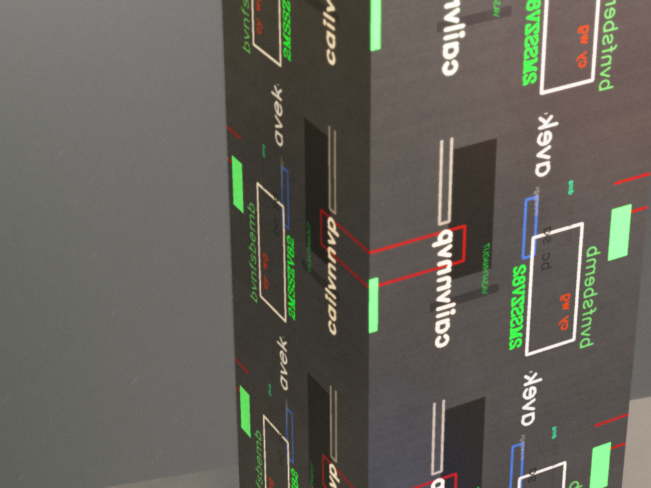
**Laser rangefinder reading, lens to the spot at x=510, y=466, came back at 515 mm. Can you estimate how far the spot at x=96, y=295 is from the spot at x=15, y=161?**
Around 460 mm

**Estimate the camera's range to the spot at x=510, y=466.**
515 mm

